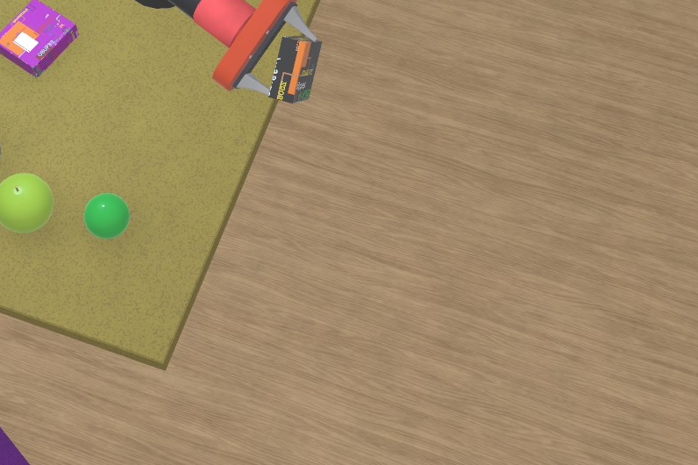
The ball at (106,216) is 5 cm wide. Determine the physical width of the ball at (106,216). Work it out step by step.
True size = 5.0 cm (as stated)
No estimate is needed, so the answer is 5.0 cm.
